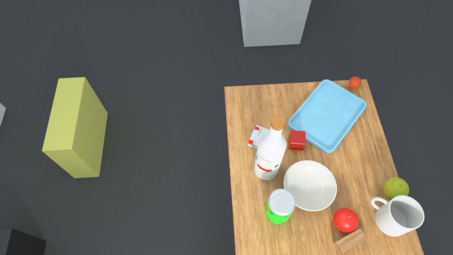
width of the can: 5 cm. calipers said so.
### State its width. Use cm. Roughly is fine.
I'll go with the given 5 cm.

